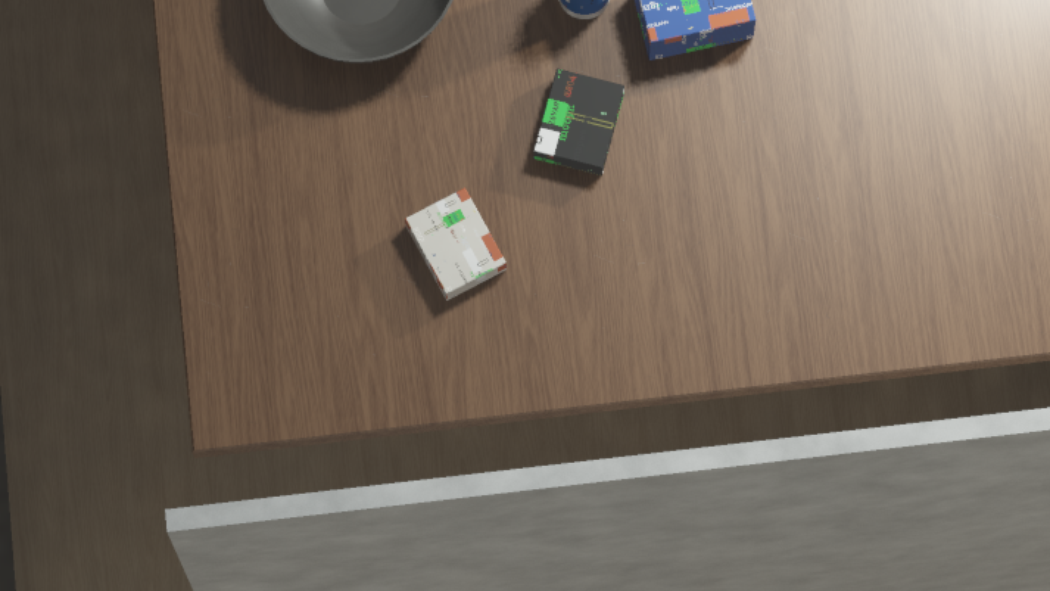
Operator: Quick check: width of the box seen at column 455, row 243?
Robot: ~0.07 m.
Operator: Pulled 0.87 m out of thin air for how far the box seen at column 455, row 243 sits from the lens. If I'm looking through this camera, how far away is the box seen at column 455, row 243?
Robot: ~4.11 m.
